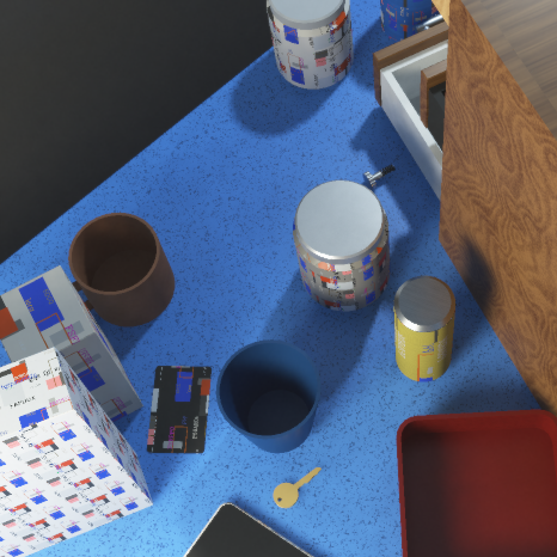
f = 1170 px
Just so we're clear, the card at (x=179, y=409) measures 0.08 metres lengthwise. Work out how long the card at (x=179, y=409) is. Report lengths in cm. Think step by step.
True span ≈ 8.0 cm (given)
No estimate is needed, so the answer is 8.0 cm.
